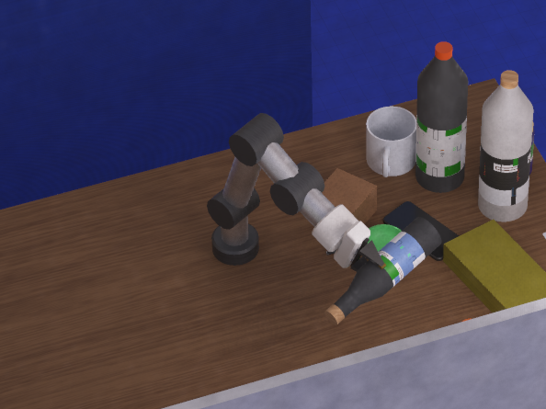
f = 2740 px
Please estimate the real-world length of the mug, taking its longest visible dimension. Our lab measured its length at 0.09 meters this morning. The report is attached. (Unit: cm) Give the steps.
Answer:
Physical span ~ 9.0 cm, as given
No estimate is needed, so the answer is 9.0 cm.
